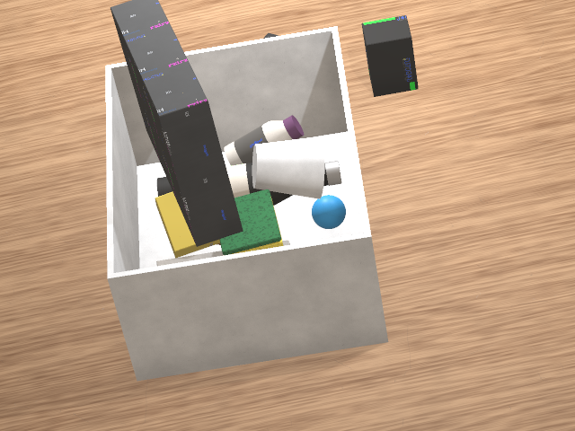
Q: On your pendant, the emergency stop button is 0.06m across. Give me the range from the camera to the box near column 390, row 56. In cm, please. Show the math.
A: Real size ≈ 10.1 cm
Opposite edges: (384, 19), (396, 93)
Apparent size = sqrt((396 - 384)^2 + (93 - 19)^2) = 75 px
Focal length ≈ 1920 px
Distance = focal length * real size / apparent size = 1920 * 10.1 / 75 = 258.6 cm
